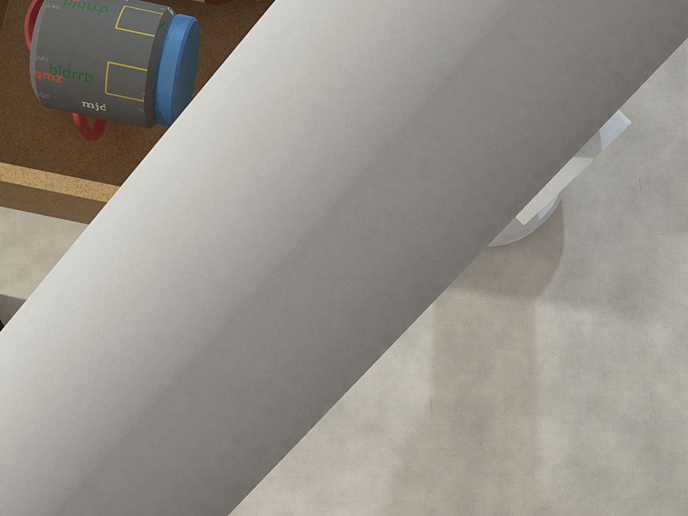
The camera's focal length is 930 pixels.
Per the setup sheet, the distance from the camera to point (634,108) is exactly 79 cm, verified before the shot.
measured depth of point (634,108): 79 cm.
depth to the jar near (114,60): 60 cm.
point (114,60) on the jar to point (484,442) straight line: 41 cm.
